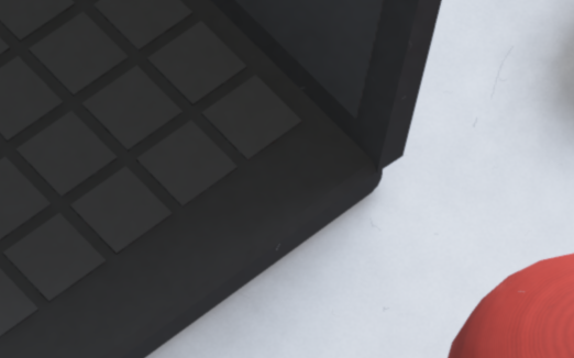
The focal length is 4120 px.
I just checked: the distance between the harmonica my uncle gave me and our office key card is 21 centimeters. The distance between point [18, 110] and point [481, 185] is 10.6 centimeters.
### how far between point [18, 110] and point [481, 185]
10.6 centimeters, going by the figure you gave.

